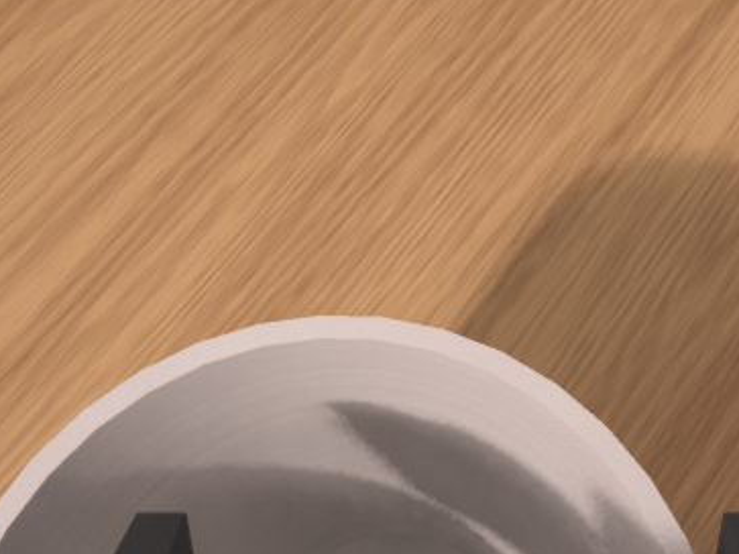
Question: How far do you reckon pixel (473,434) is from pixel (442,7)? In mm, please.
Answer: 157 millimeters

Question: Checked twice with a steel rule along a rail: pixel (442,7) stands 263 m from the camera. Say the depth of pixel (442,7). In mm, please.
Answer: That 263 m doesn't fit this picture. I'd estimate 263 millimeters.

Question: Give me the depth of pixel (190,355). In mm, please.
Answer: 123 millimeters

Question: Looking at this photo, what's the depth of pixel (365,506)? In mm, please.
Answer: 189 millimeters

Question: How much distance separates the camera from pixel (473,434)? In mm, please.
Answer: 140 millimeters

